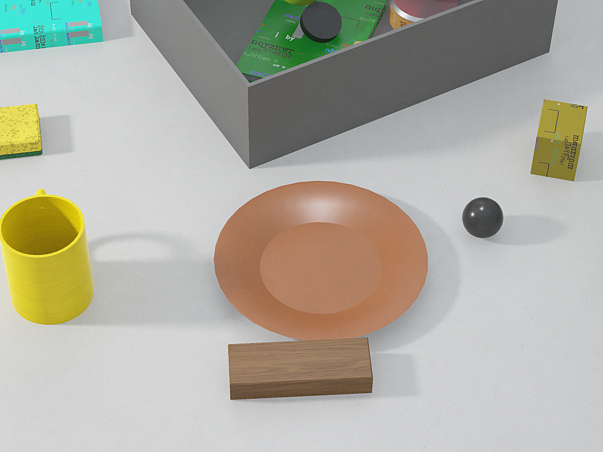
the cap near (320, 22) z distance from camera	179 cm
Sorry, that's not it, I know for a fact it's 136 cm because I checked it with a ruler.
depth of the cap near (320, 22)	136 cm
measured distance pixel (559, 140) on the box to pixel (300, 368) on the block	30 cm
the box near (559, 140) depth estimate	124 cm
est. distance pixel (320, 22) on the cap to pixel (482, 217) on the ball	27 cm
